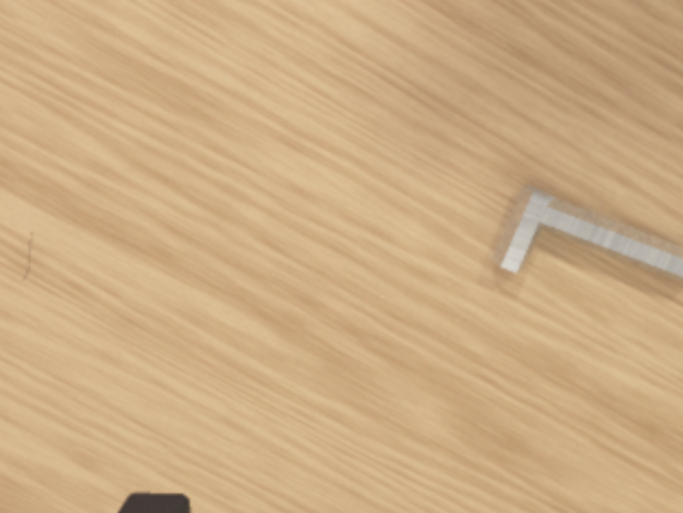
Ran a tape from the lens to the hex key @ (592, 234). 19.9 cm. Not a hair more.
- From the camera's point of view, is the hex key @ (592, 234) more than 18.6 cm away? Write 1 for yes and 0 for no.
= 1
